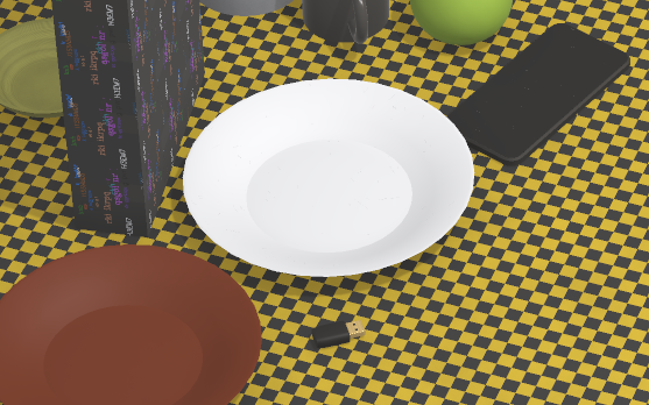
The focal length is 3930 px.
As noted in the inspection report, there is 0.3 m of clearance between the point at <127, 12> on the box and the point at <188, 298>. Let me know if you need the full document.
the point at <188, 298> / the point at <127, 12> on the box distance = 0.3 m
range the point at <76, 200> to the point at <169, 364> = 0.2 m
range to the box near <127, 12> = 3.7 m
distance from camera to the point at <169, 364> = 3.7 m
